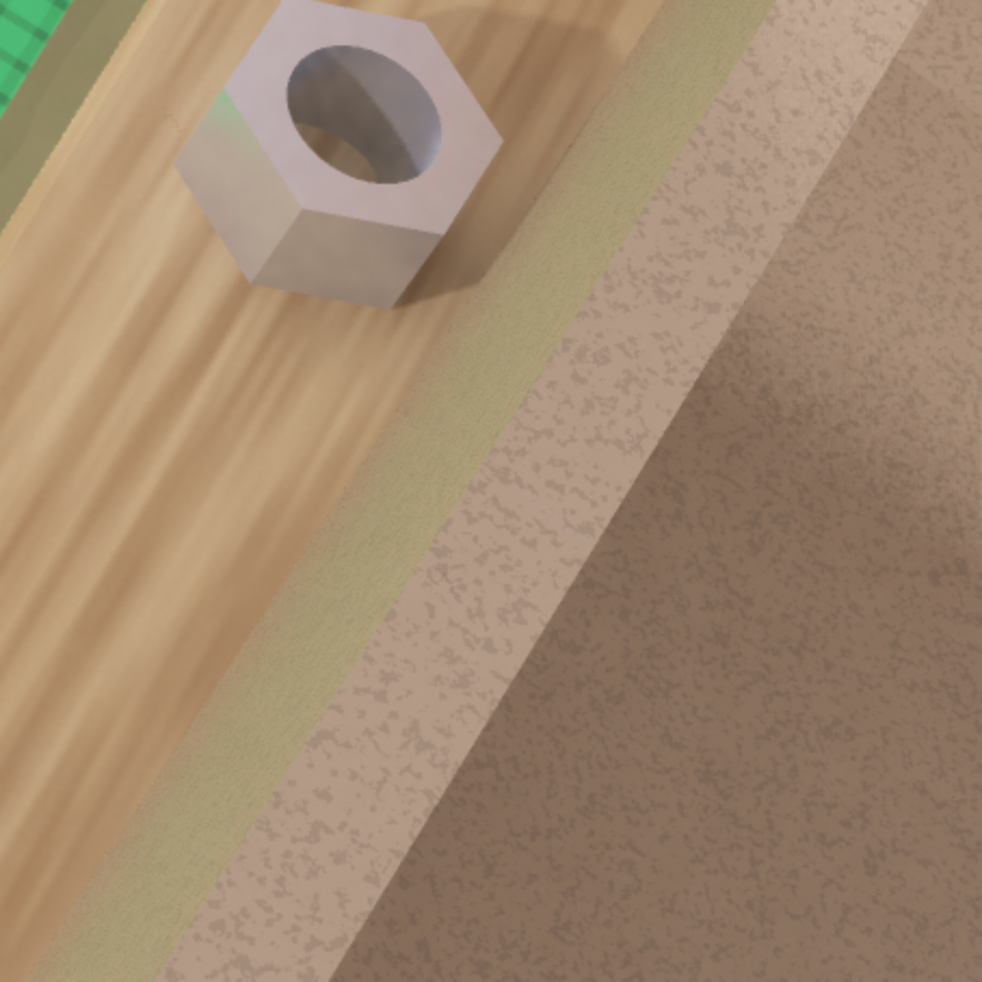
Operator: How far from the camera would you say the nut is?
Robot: 0.87 m
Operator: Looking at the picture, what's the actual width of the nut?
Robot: 0.032 m
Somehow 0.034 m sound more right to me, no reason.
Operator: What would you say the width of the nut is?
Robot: 0.032 m
